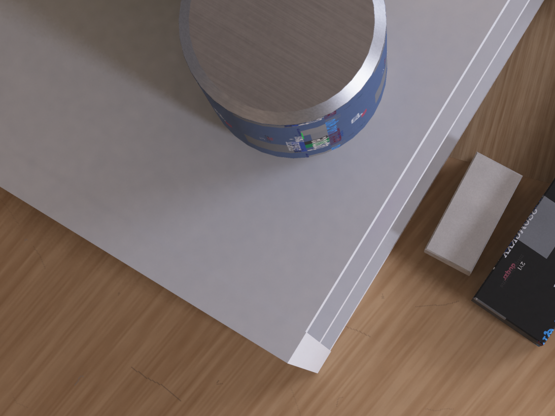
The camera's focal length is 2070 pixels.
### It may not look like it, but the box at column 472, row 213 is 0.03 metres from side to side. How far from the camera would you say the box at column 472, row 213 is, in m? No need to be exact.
1.2

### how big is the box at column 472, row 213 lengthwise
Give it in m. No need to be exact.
0.07

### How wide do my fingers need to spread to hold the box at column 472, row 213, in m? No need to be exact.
0.03

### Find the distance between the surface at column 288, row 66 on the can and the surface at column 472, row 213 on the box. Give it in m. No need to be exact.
0.45

